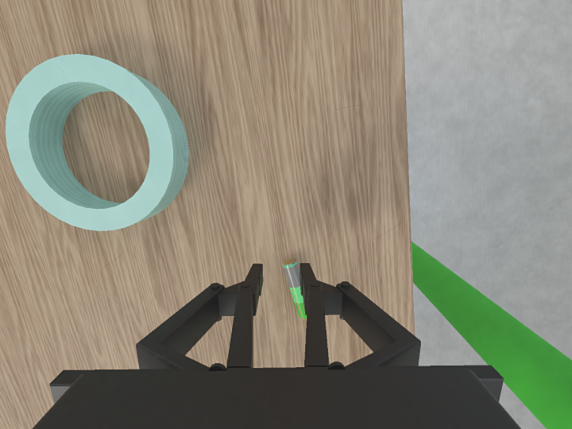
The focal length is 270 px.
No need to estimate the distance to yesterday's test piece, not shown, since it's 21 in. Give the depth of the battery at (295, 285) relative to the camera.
8 in.

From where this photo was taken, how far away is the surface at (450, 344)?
42 in.

